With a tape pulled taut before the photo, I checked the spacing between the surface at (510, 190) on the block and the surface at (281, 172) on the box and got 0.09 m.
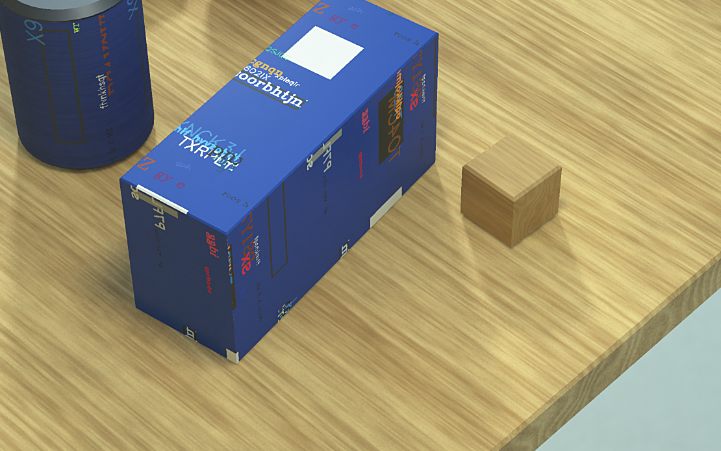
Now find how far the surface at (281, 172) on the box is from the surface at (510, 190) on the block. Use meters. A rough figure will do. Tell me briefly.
0.09 m, as you mentioned.
